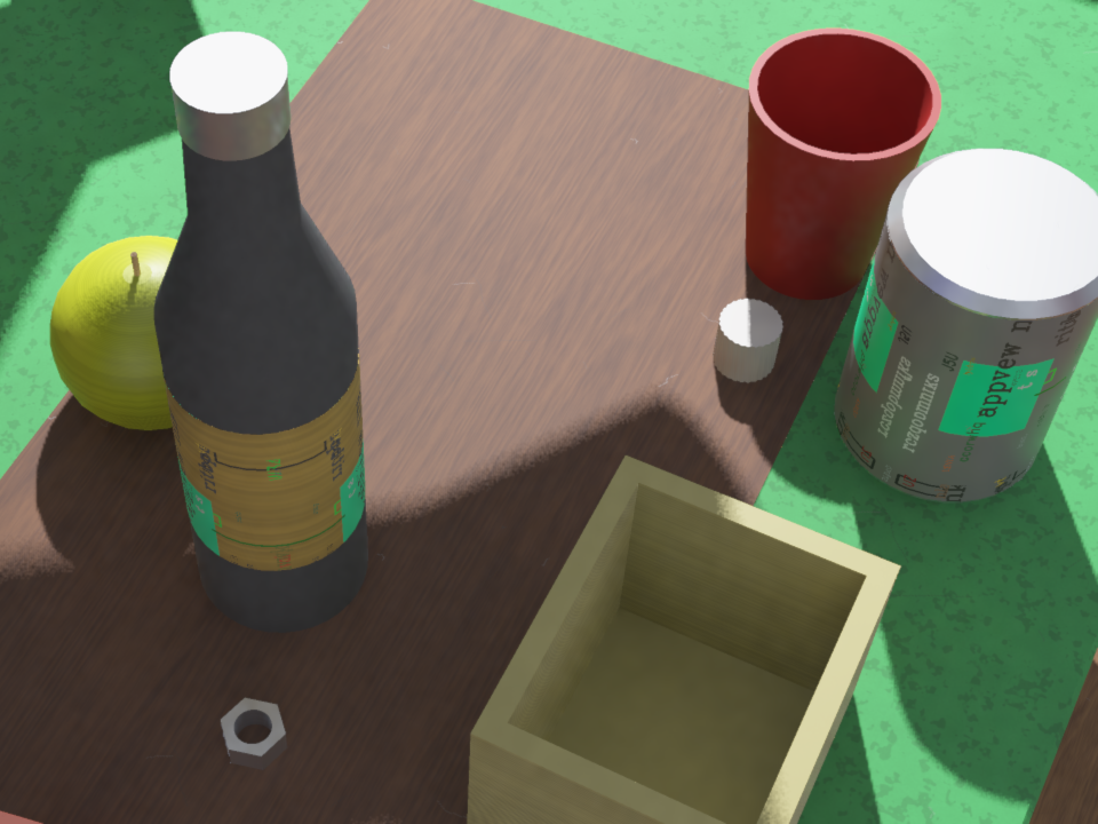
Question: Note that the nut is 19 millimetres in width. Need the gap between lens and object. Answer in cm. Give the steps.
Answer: Real size ≈ 1.9 cm (as stated)
Endpoints: (226, 741), (282, 726)
Apparent size = √((282 − 226)² + (741 − 726)²) = 58 px
Focal length ≈ 1900 px
Depth = focal length × real size / apparent size = 1900 × 1.9 / 58 = 62.2 cm
